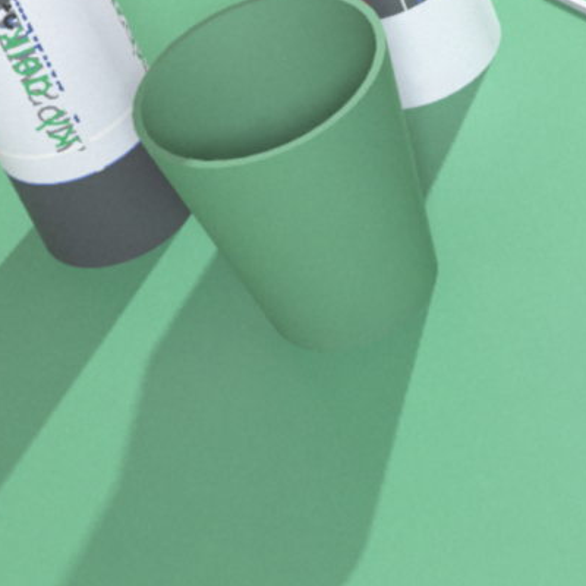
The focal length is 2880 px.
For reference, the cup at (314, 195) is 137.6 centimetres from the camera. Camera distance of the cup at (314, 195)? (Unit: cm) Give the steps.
Distance from the camera = 137.6 cm (your figure)
There's nothing to calculate: the depth is 137.6 cm.
